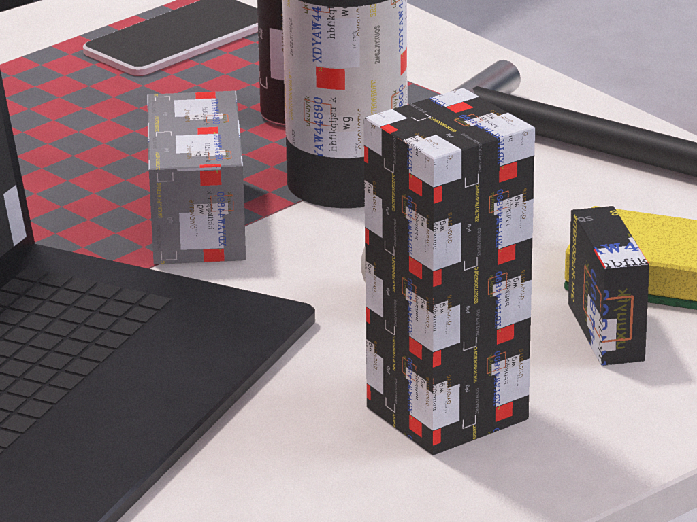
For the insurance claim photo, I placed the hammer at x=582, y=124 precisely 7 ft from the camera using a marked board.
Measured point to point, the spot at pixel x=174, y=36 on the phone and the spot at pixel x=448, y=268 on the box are 2 ft apart.
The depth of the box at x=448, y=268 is 6 ft.
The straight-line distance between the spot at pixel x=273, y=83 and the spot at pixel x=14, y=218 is 1 ft.
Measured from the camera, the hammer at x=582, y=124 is 7 ft away.
